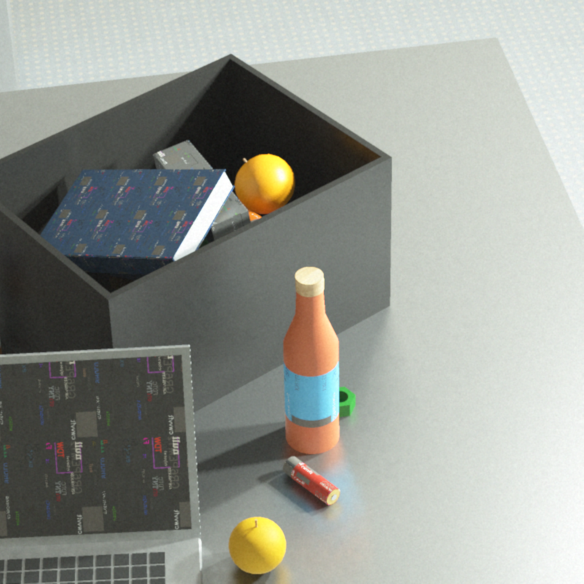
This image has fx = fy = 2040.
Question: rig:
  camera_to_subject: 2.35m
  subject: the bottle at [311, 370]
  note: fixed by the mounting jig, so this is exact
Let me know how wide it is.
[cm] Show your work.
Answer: Distance ≈ 235.0 cm, as given
Endpoints: (283, 360), (338, 360)
Size in the image = 338 − 283 = 55 px
Actual size = distance × size in the image ÷ focal length = 235.0 × 55 ÷ 2040 = 6.3 cm
